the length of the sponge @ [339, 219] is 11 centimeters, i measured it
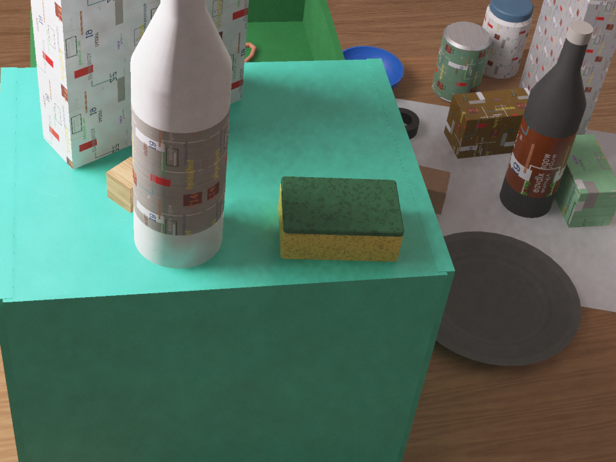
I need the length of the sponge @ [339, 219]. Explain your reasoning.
Actual span ~ 11.0 cm, as given
There's nothing to calculate: the length is 11.0 cm.
